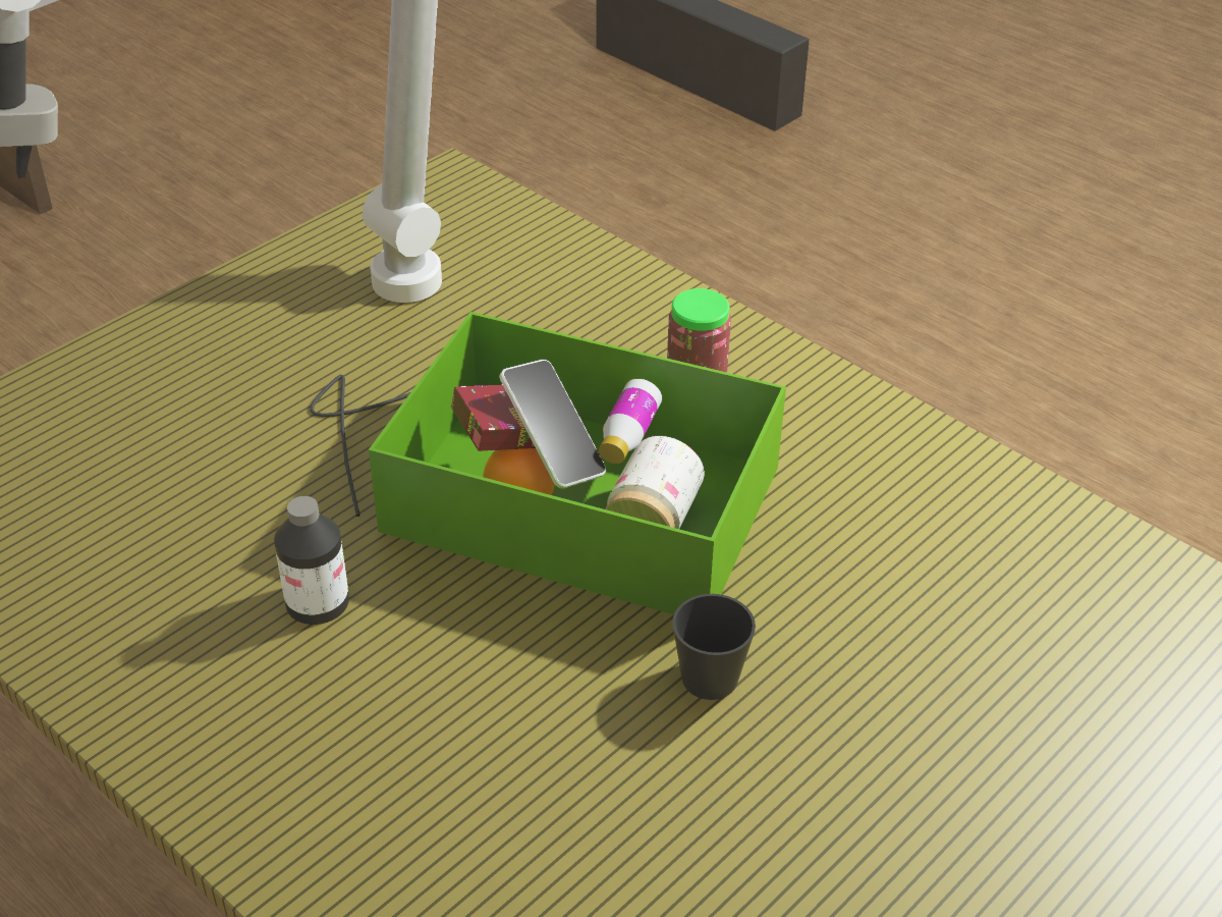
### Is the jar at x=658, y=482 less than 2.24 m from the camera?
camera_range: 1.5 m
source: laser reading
yes

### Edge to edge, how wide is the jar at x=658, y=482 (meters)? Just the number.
0.07

